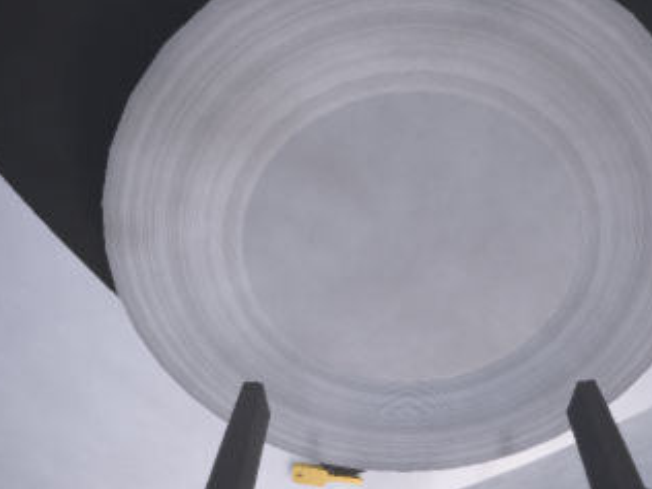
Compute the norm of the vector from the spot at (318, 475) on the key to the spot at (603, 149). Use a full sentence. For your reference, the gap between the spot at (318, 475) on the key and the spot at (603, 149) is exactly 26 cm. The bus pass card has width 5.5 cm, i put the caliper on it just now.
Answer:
Between the spot at (318, 475) on the key and the spot at (603, 149), the distance is 26 cm.
